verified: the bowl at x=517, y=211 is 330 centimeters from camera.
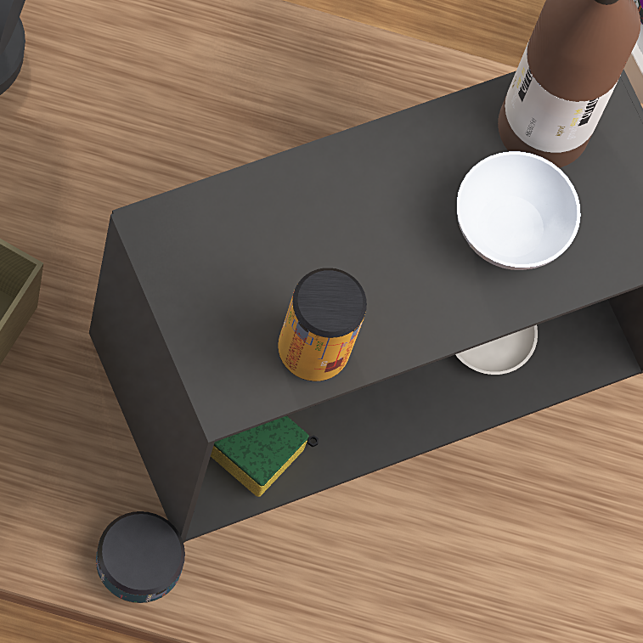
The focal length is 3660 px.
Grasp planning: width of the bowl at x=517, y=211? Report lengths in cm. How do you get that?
Distance from the camera = 330.0 cm (from the question)
Opposite edges: (457, 210), (579, 210)
Span in the image = 579 − 457 = 122 px
Physical span = distance from the camera × span in the image ÷ focal length = 330.0 × 122 ÷ 3660 = 11.0 cm
